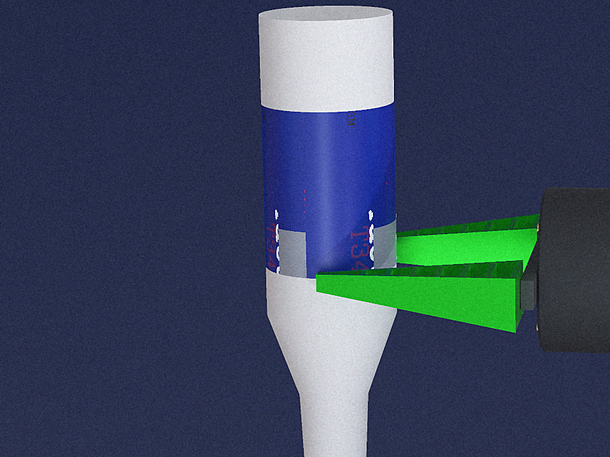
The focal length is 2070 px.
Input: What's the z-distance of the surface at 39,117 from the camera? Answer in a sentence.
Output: It's 1.984 m away.
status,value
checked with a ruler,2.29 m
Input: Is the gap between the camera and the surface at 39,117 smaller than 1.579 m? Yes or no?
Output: No
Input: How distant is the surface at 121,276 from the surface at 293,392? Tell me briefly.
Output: Straight line: 0.234 m.
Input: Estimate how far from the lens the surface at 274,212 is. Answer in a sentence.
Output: The camera is 1.068 m from the surface at 274,212.
